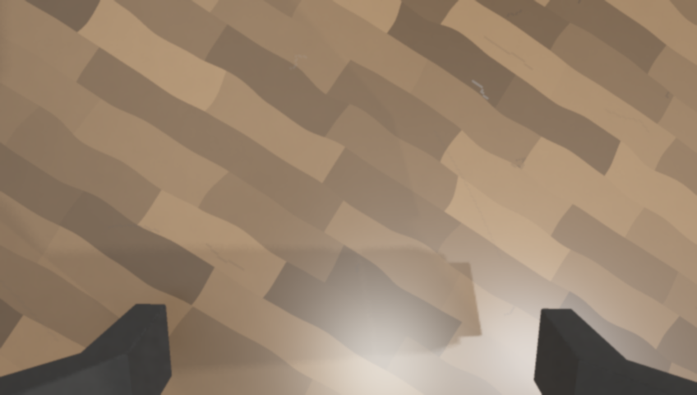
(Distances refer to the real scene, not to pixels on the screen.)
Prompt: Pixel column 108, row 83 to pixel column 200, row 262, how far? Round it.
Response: 2 inches.

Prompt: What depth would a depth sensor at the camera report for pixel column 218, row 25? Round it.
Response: 5 inches.

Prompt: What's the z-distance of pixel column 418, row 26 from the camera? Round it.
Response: 6 inches.

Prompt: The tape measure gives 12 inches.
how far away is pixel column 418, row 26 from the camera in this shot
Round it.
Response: 12 inches.

